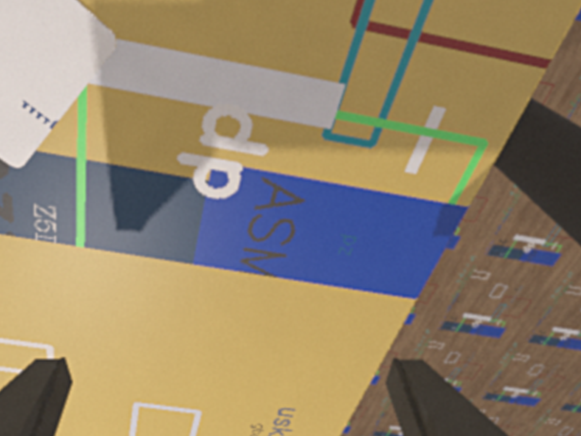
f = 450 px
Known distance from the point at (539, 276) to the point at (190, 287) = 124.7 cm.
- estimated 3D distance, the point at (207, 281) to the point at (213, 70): 7.7 cm
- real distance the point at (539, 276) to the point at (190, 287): 124.7 cm
